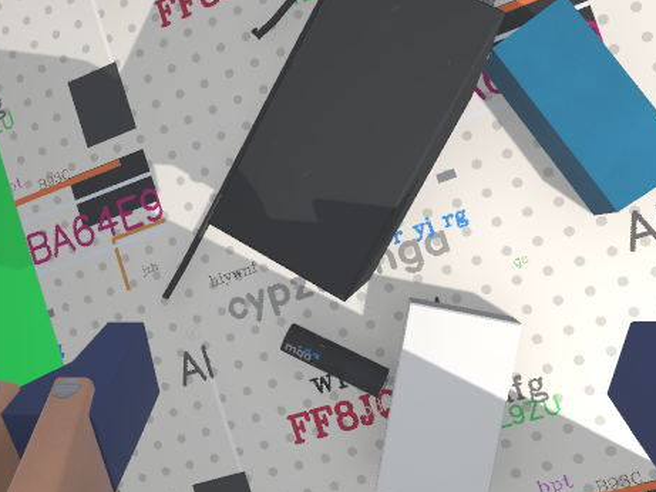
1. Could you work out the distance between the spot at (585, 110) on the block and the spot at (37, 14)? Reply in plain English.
Going straight from the spot at (585, 110) on the block to the spot at (37, 14) covers 27.4cm.
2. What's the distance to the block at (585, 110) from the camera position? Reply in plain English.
The range from the camera to the block at (585, 110) is 19.8cm.
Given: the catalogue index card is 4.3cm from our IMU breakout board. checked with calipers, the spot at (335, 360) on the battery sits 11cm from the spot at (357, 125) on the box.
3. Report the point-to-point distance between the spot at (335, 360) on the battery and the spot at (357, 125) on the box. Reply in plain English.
The Euclidean distance from the spot at (335, 360) on the battery to the spot at (357, 125) on the box measures 11cm.
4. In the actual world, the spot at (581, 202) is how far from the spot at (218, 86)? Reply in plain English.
The direct distance between the spot at (581, 202) and the spot at (218, 86) works out to 16.7cm.
